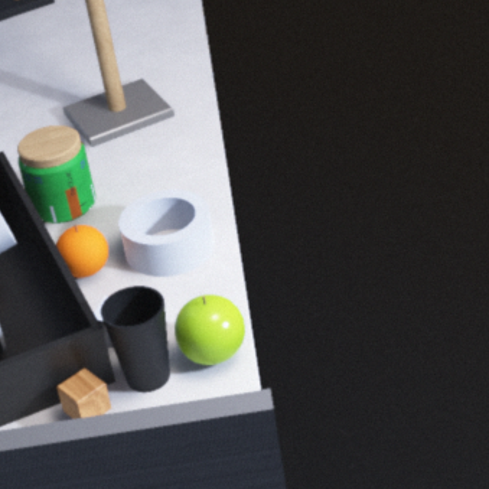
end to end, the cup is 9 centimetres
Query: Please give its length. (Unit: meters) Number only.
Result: 0.09
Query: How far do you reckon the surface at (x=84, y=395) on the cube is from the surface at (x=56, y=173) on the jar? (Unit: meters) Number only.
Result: 0.3
